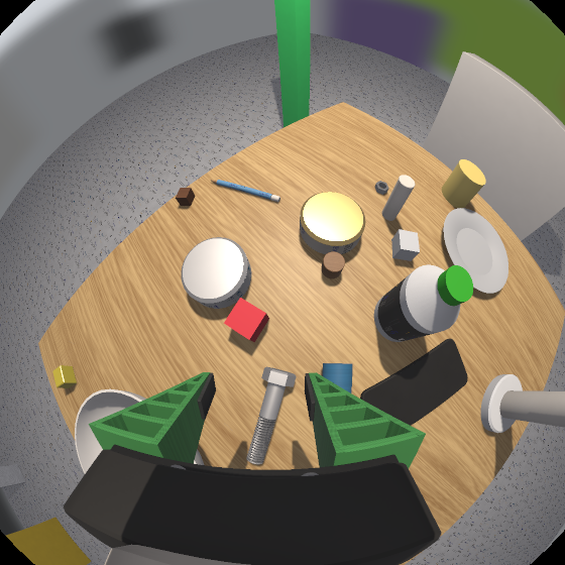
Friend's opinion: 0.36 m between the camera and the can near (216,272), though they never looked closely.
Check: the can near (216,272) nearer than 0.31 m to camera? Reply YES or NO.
YES
